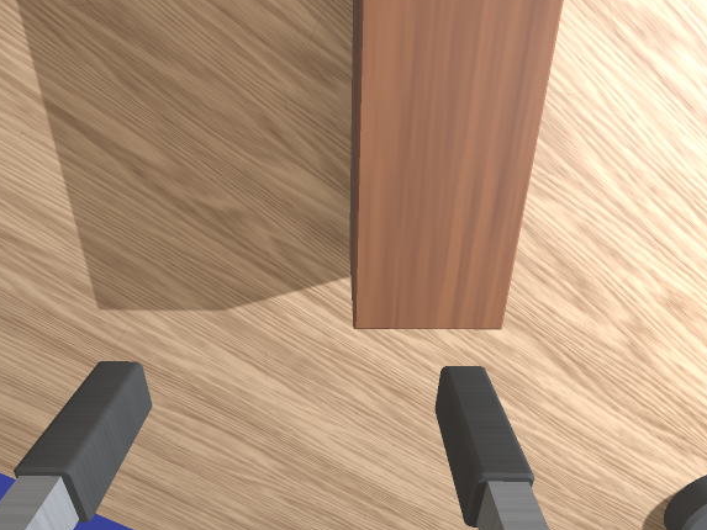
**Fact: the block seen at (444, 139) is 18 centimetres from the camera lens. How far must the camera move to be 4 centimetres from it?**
It works out to 14 centimetres.

